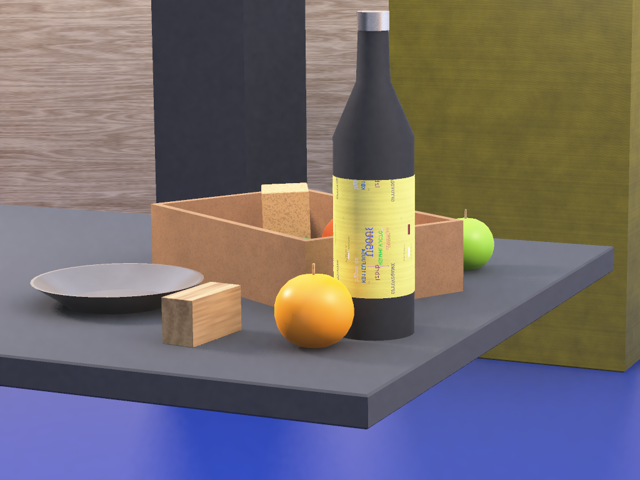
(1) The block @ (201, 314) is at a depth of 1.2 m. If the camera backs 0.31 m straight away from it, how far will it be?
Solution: 1.51 m.
